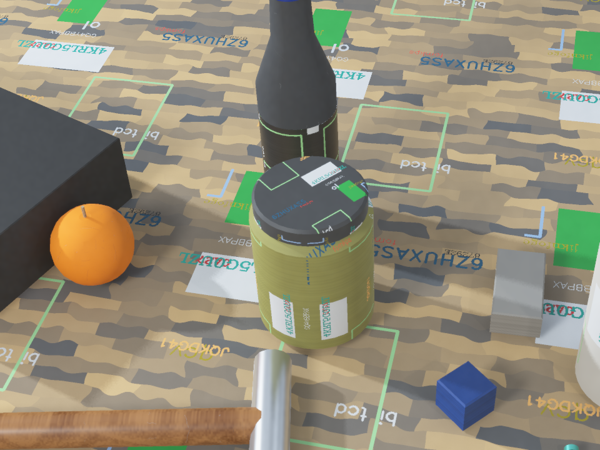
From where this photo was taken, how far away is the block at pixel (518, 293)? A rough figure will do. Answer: 30 in
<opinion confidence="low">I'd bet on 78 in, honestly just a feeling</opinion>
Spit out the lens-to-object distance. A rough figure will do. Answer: 30 in
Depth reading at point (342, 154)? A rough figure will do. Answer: 36 in
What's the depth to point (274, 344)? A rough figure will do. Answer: 30 in
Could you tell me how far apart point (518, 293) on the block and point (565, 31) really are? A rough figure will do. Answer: 15 in
